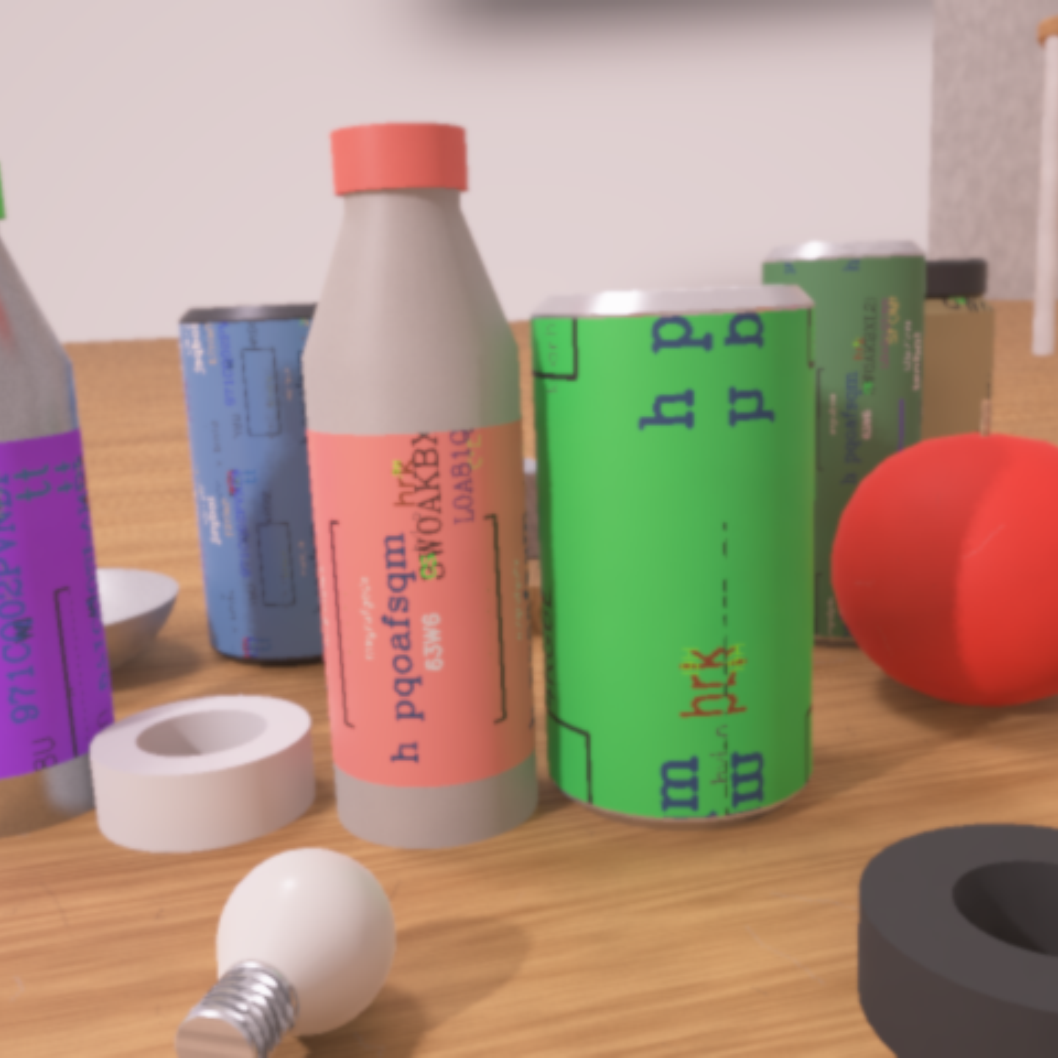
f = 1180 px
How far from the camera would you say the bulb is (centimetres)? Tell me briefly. About 18.7 centimetres from the camera.
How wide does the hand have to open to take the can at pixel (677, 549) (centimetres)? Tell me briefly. Maybe 6.2 centimetres.
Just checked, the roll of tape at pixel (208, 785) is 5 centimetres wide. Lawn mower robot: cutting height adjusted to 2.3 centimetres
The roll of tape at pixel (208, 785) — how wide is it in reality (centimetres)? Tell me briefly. 5 centimetres
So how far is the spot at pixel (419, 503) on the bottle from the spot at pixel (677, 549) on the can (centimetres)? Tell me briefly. Straight line: 5.7 centimetres.
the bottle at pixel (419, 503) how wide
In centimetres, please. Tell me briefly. 4.8 centimetres
